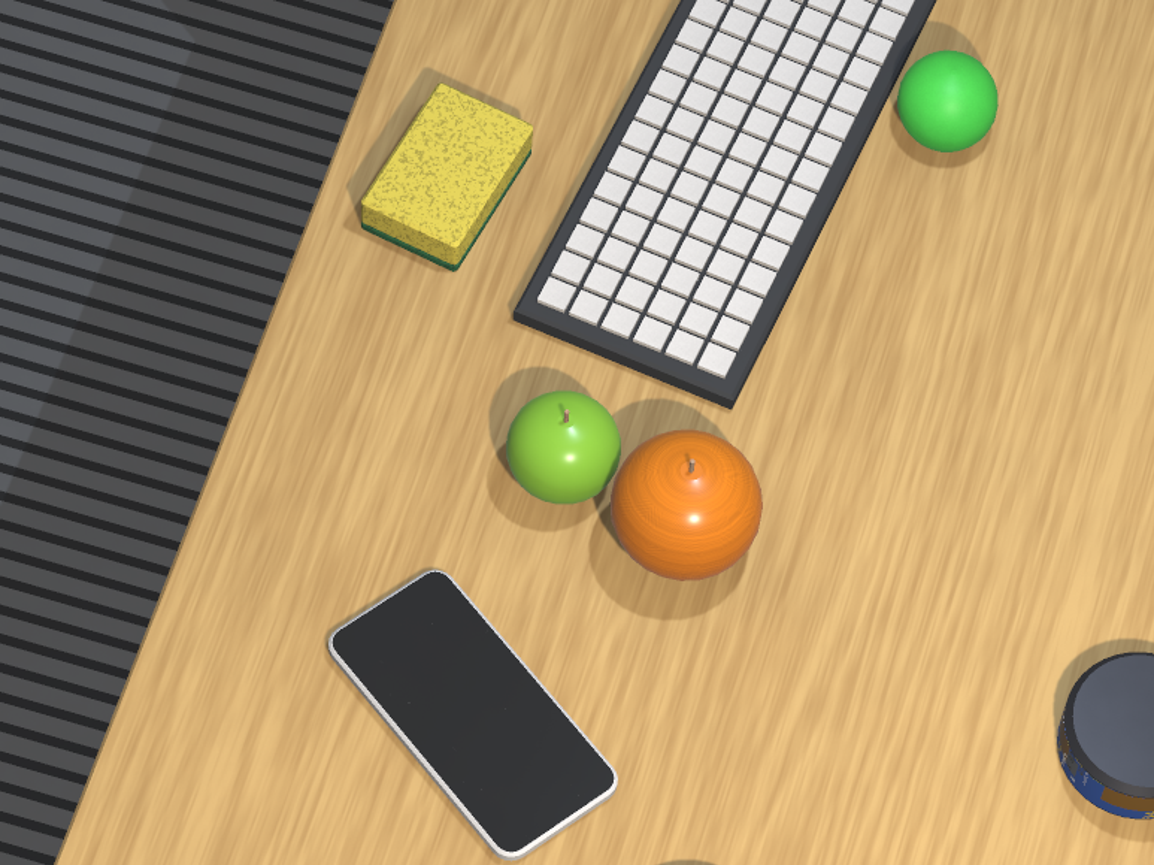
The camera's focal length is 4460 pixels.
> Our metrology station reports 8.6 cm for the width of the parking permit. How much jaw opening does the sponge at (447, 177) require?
7 cm
